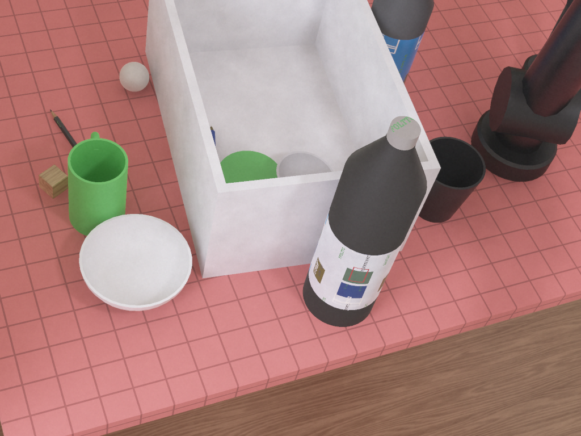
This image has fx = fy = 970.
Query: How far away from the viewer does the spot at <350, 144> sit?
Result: Somewhere near 131.9 cm.
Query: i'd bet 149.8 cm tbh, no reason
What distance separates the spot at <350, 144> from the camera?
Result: That's 131.9 cm.
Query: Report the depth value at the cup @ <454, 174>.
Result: It's about 127.2 cm away.
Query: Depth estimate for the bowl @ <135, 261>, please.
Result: 115 cm, roughly.
